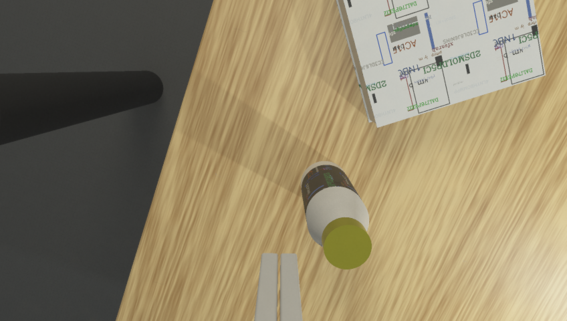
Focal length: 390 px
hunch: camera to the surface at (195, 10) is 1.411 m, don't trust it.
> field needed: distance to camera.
1.036 m
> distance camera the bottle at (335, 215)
0.261 m
